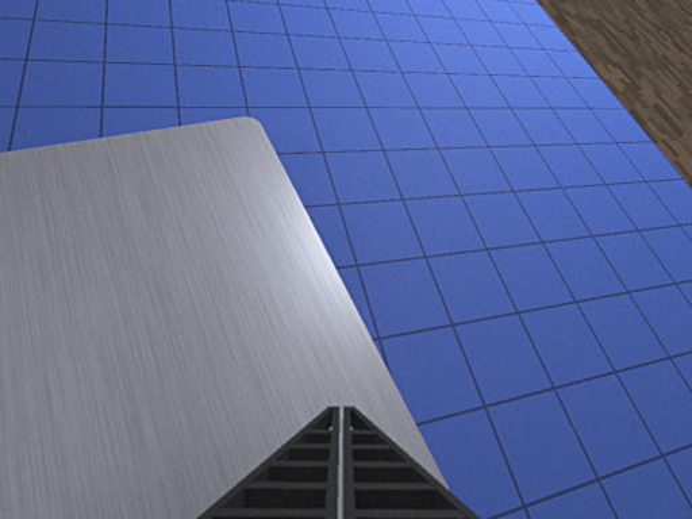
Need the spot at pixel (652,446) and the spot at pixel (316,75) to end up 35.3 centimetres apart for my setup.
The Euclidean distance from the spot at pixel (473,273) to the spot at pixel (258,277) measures 16.8 centimetres.
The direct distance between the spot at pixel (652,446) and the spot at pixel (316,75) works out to 41.9 centimetres.
